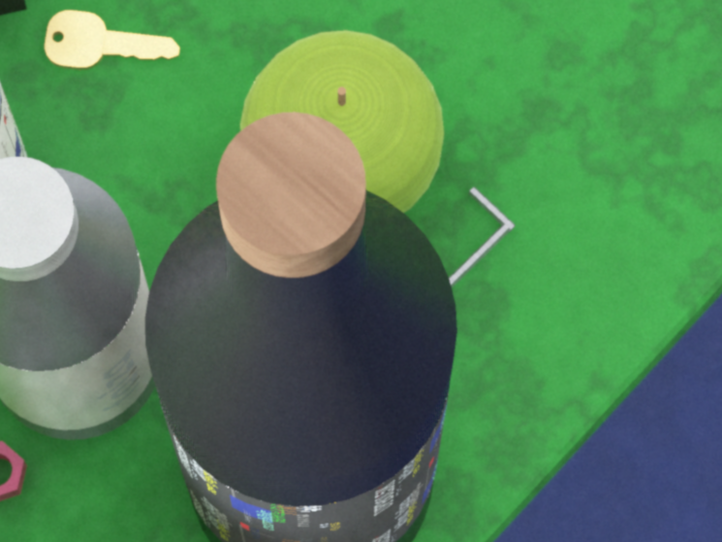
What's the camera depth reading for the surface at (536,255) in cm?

84

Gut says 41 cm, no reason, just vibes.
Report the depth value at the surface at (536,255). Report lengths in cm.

84

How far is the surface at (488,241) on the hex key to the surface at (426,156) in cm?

5

